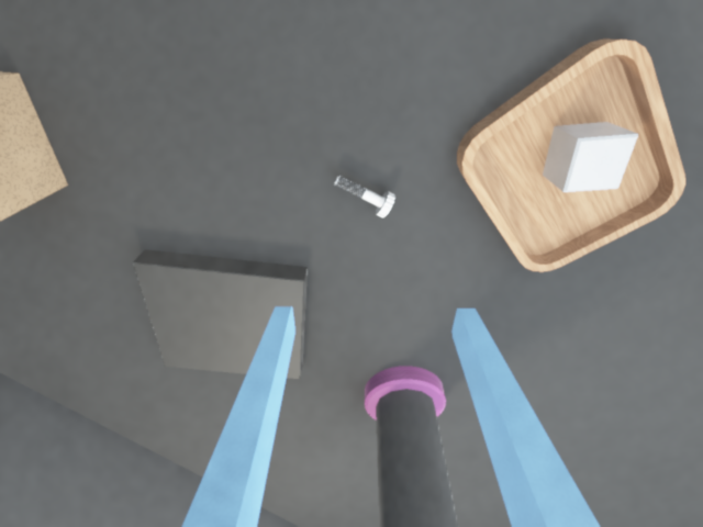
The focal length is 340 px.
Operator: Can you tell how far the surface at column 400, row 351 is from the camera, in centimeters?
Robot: 35.7 centimetres
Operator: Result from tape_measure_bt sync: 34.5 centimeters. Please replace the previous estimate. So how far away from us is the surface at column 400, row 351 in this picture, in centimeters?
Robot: 34.5 centimetres
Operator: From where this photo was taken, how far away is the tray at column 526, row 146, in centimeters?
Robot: 22.4 centimetres
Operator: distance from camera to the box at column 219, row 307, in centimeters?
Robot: 29 centimetres
